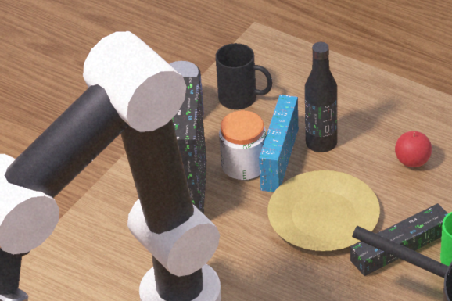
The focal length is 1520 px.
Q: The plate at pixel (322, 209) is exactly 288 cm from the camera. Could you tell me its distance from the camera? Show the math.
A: Depth ≈ 288.0 cm (from the question)
So the depth is 288.0 cm.
